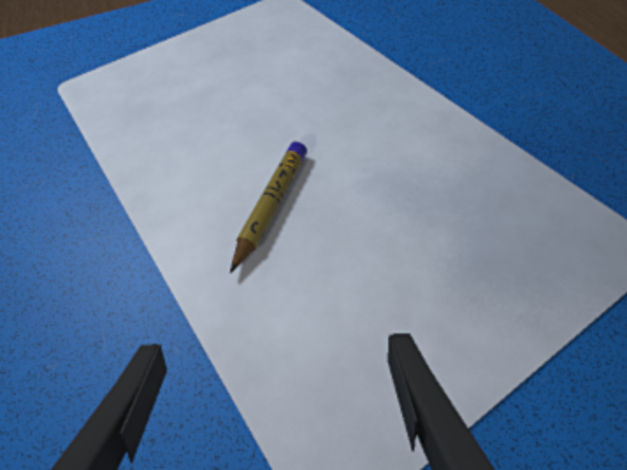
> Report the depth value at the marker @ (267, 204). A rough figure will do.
0.29 m
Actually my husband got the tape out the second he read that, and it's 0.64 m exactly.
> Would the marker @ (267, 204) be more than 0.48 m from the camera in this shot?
Yes
